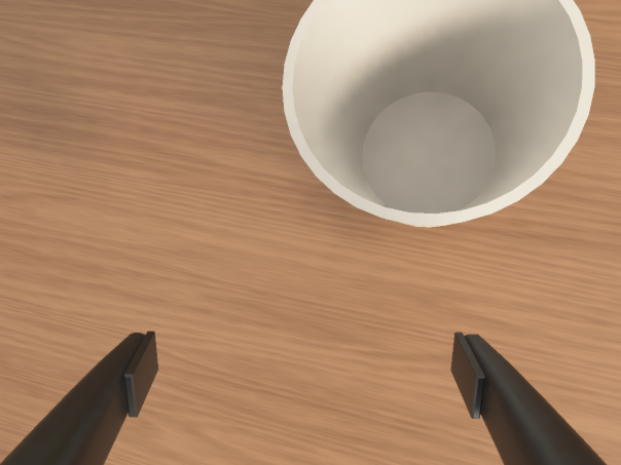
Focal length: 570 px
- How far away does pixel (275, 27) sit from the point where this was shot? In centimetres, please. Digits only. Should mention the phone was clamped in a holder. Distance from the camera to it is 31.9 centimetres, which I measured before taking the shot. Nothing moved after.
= 31.9
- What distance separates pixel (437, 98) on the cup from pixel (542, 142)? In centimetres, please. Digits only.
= 9
